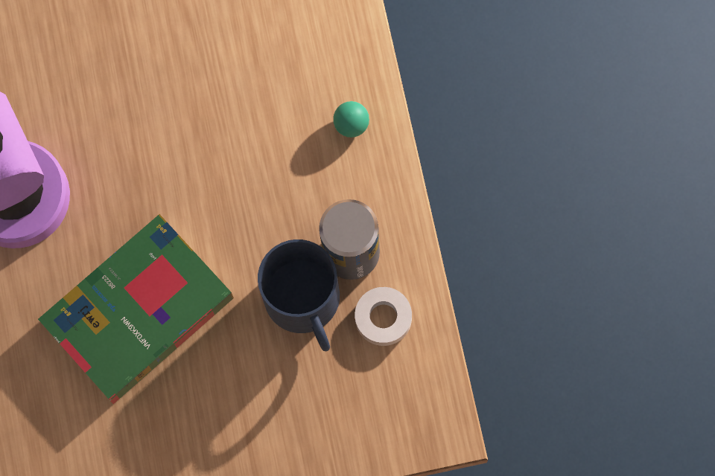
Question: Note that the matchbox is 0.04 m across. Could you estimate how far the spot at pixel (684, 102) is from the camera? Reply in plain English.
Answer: The z-distance from the camera to the spot at pixel (684, 102) is 3.03 m.

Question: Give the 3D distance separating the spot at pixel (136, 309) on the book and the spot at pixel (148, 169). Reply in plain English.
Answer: The Euclidean distance from the spot at pixel (136, 309) on the book to the spot at pixel (148, 169) measures 0.18 m.

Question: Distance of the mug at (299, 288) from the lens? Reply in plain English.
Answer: The camera sees the mug at (299, 288) at a depth of 2.18 m.

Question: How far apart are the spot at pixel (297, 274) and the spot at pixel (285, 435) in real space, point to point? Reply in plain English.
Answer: Between the spot at pixel (297, 274) and the spot at pixel (285, 435), the distance is 0.19 m.

